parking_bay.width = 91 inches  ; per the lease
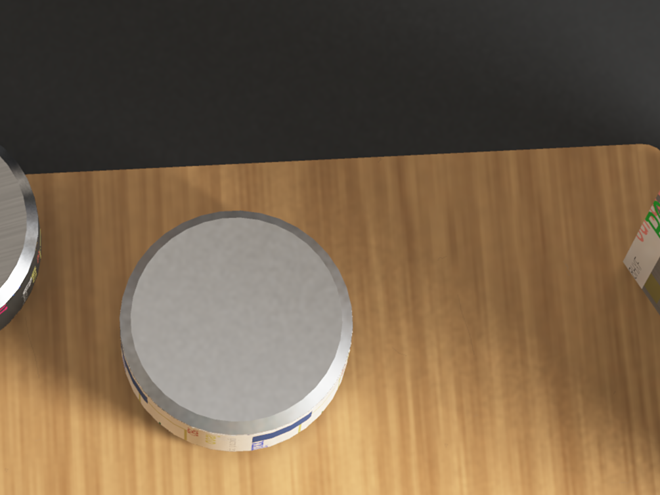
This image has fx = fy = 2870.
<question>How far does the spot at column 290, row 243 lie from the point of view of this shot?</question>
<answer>41 inches.</answer>
